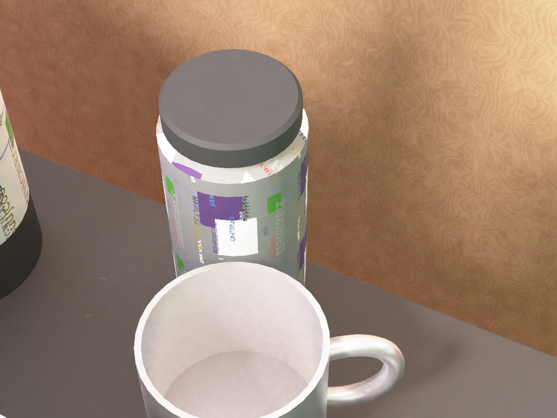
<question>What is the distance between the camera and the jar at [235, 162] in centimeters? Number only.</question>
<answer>43.9</answer>
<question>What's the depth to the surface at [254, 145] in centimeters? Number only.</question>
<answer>43.4</answer>
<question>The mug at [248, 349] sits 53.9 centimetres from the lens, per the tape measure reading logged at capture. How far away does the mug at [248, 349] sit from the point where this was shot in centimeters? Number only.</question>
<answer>53.9</answer>
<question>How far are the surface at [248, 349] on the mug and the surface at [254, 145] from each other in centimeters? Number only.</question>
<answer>14.5</answer>
